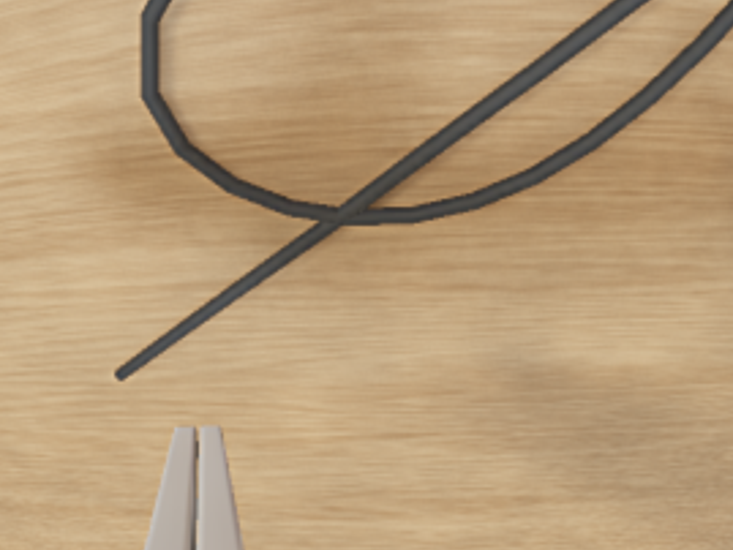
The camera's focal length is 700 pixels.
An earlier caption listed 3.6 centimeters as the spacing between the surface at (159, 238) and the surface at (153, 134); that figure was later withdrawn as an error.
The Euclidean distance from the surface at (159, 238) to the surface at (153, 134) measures 3.9 centimeters.
